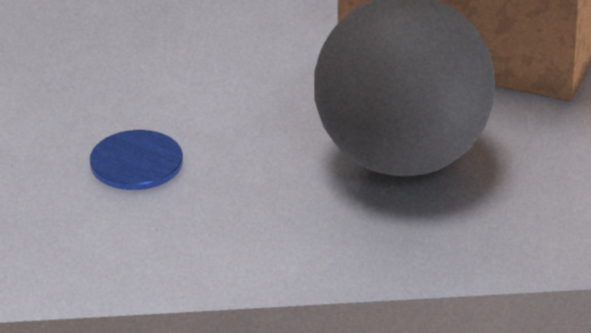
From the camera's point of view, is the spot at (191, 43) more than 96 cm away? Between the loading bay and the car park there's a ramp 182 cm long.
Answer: no
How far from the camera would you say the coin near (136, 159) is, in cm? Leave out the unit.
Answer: 59
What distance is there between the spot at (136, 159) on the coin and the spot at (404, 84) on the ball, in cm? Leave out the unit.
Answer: 7
